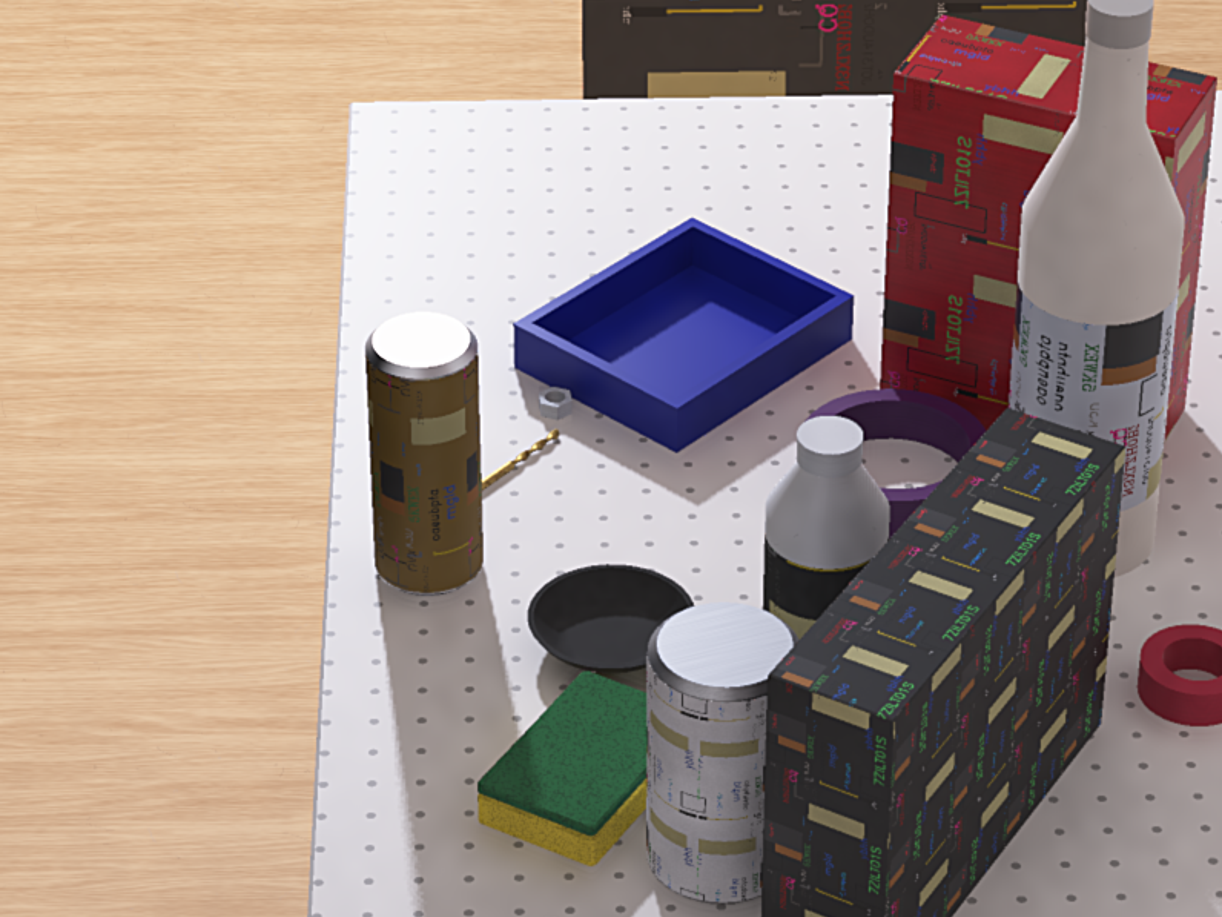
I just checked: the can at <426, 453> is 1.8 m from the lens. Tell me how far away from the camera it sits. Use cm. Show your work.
Depth = 180.0 cm (from the question)
Answer: 180.0 cm
